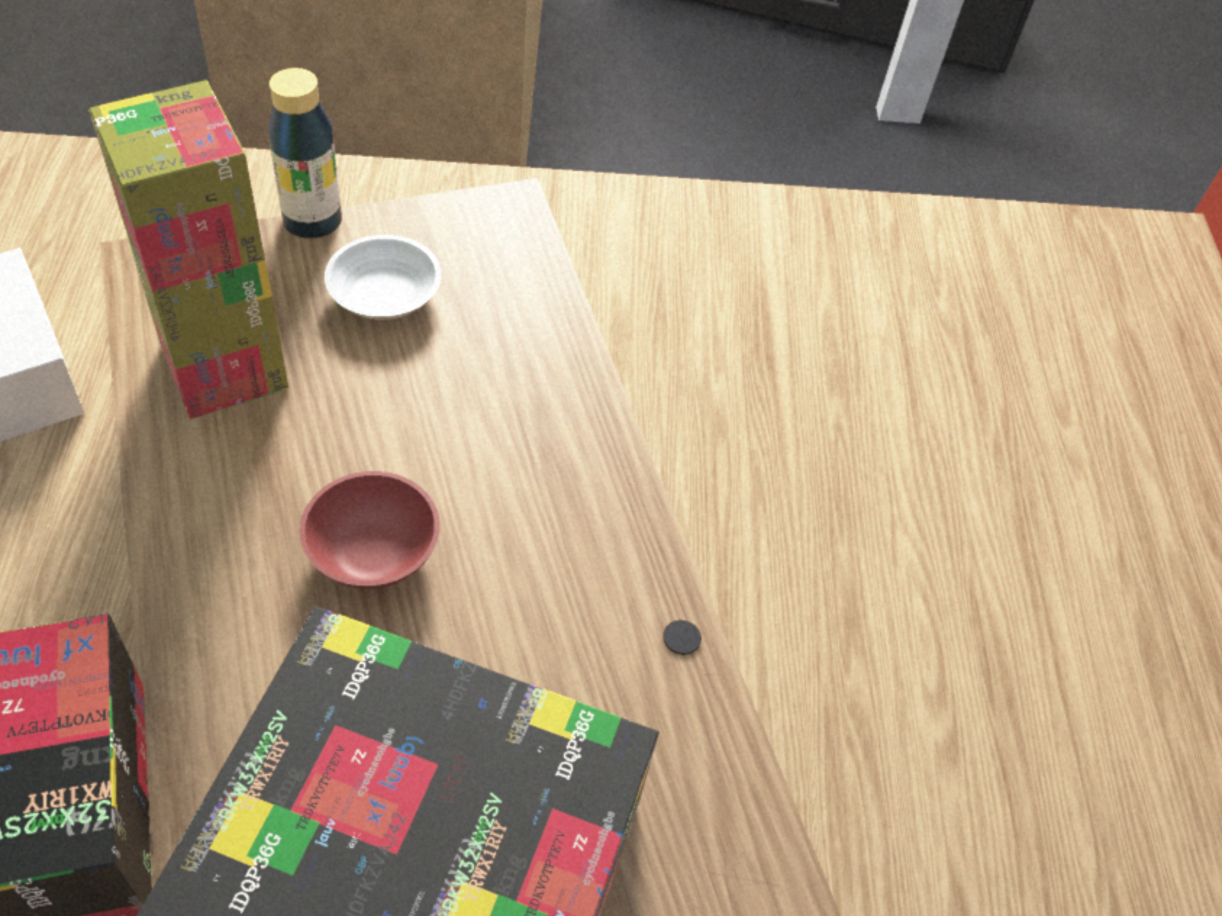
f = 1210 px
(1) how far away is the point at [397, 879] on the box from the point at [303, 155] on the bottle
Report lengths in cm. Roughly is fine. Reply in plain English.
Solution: 49 cm
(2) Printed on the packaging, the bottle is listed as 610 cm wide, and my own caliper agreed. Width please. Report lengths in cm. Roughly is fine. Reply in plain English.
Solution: 610 cm can't be right. It looks like about 4 cm.
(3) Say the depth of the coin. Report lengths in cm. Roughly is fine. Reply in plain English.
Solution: About 67 cm from the camera.
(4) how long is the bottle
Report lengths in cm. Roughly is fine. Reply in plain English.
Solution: Roughly 11 cm.
